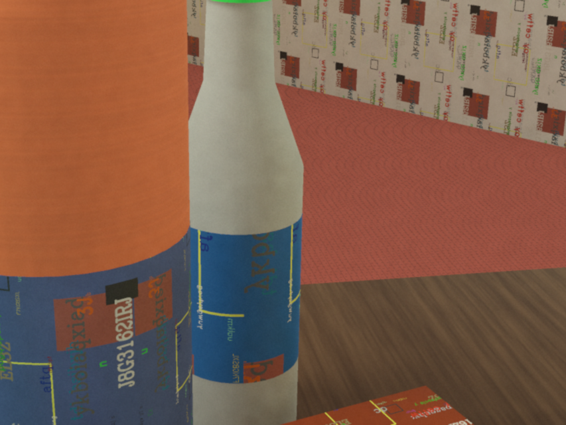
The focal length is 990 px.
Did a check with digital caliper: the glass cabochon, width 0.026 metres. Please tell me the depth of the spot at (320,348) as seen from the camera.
0.581 metres
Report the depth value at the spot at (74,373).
0.31 metres
